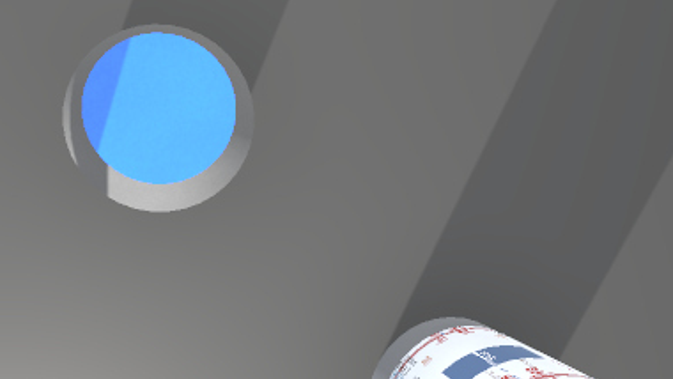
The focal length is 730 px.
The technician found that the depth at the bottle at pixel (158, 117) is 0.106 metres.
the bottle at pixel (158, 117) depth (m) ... 0.106
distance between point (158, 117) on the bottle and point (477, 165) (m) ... 0.108
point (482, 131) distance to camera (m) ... 0.193
